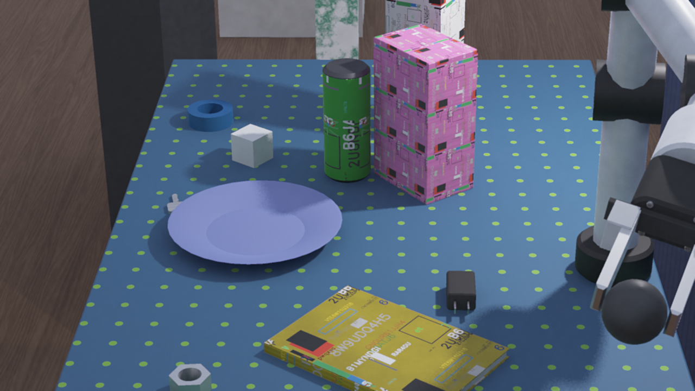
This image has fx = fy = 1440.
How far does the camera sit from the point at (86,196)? Approx. 362 centimetres
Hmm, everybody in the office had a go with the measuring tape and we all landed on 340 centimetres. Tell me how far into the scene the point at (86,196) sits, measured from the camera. 340 centimetres
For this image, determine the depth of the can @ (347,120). Approx. 150 centimetres
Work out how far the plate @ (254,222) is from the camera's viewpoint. Approx. 145 centimetres
